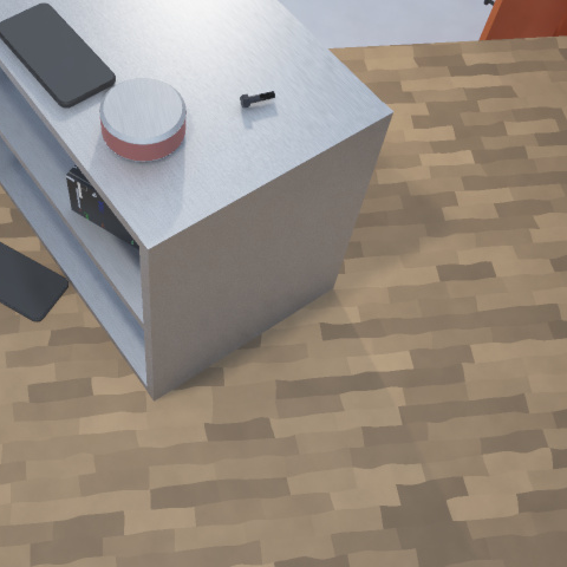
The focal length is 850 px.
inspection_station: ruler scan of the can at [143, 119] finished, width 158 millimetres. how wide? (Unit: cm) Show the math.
Physical size = 15.8 cm (your figure)
So the width is 15.8 cm.
